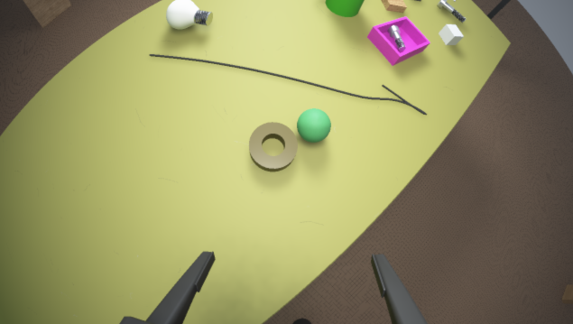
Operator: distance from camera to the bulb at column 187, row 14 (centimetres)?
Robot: 35.9
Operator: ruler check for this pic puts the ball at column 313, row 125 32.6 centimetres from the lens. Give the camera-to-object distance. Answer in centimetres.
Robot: 32.6
